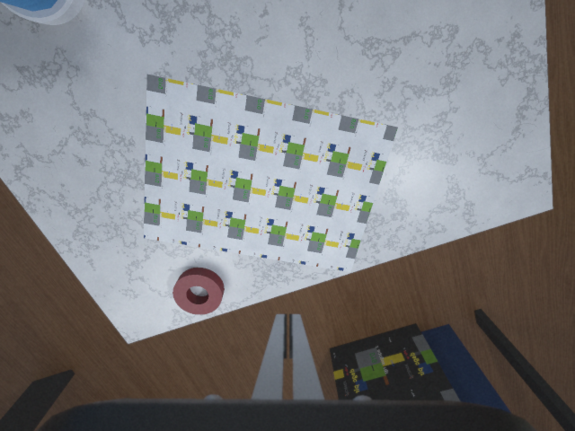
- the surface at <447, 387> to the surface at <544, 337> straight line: 33.8 inches.
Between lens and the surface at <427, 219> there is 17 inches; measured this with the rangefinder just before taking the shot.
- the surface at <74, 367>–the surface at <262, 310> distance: 47.5 inches.
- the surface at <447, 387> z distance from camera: 53.5 inches.
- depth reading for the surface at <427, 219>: 17 inches.
